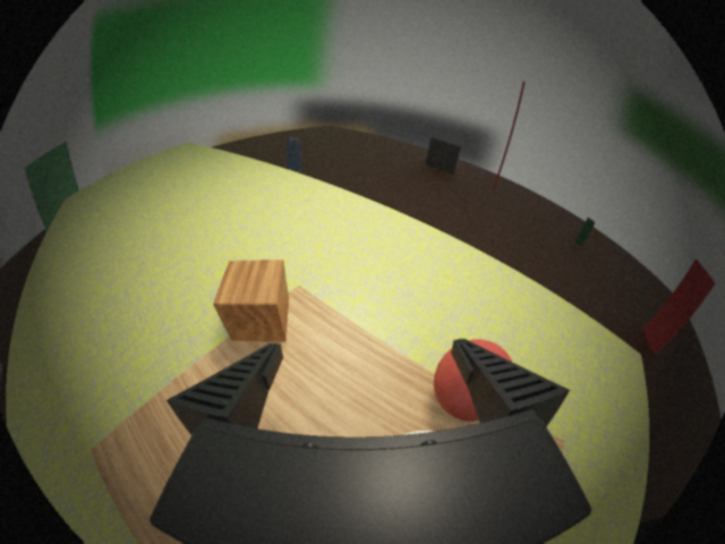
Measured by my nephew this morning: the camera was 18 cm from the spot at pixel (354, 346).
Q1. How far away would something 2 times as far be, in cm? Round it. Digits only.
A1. 36

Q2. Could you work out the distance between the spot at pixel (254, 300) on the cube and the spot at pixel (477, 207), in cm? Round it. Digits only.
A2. 239

